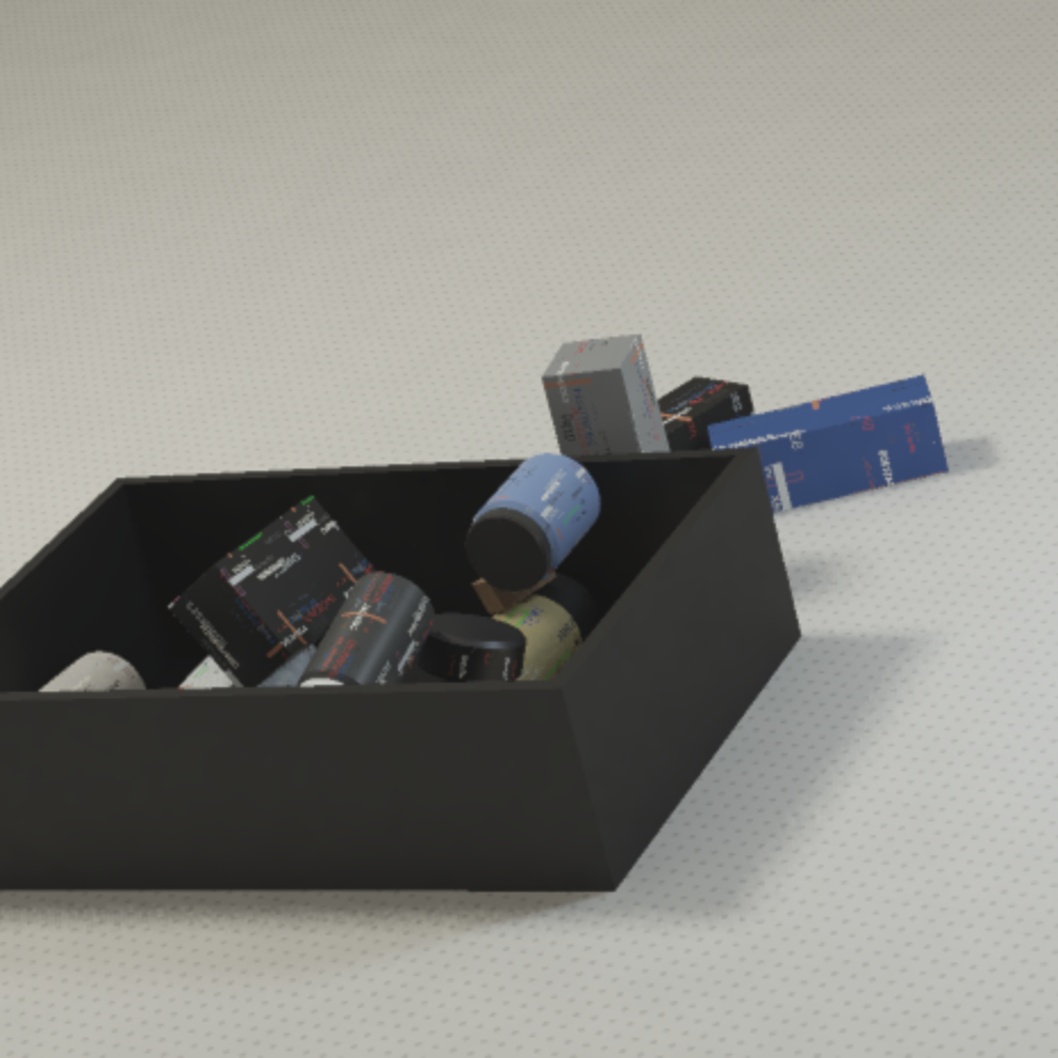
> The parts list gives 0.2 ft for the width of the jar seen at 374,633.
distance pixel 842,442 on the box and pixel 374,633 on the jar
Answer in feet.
1.8 ft
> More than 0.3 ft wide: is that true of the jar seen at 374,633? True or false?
false
